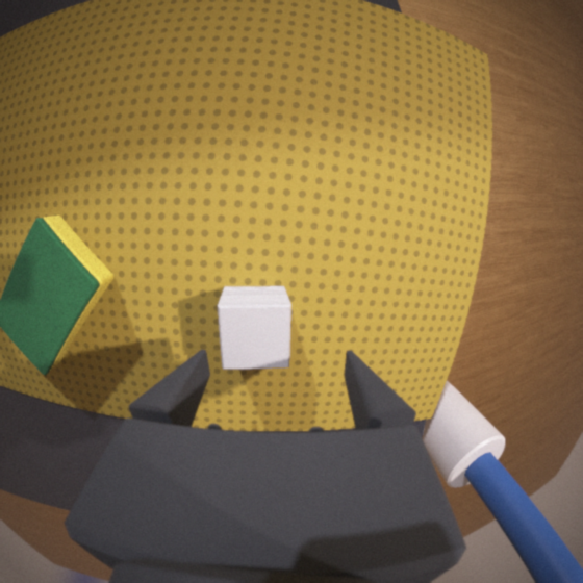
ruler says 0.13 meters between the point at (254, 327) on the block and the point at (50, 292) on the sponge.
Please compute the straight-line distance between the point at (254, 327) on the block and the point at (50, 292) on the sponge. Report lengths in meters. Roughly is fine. 0.13
